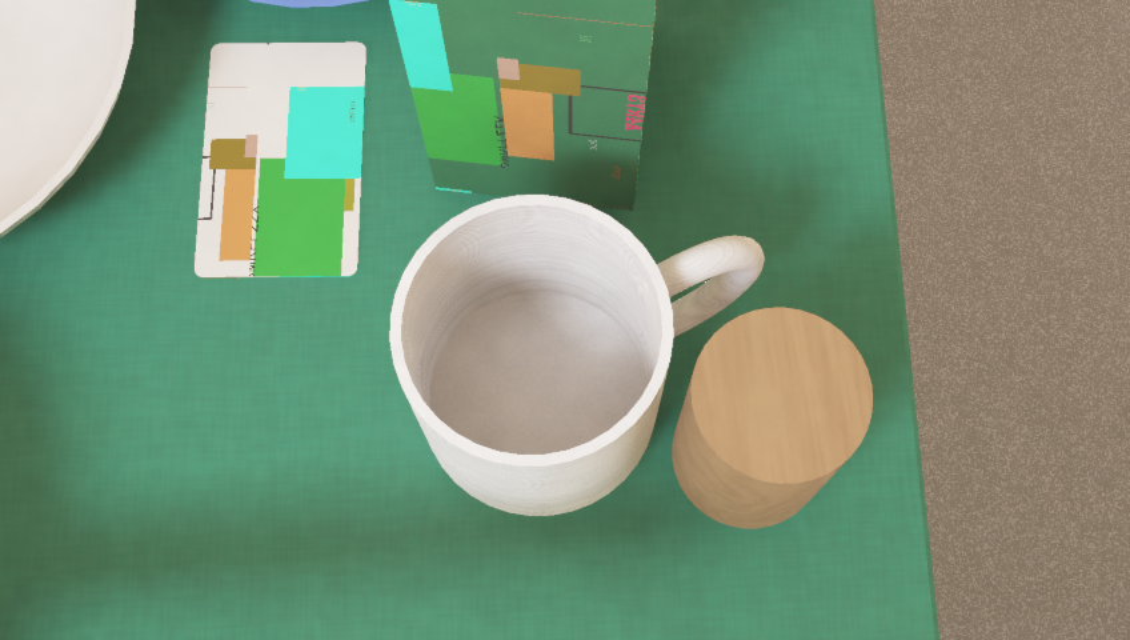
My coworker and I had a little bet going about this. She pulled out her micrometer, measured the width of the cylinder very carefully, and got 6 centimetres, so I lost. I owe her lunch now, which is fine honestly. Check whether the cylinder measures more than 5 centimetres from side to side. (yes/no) yes
